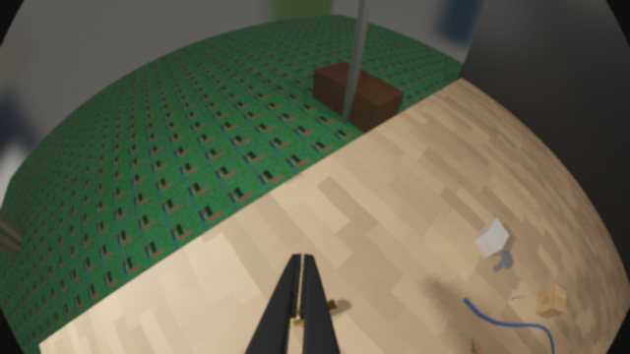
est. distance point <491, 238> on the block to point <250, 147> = 131.3cm.
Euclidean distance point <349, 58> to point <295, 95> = 115.8cm.
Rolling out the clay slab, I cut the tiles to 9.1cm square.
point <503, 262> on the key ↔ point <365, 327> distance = 18.2cm.
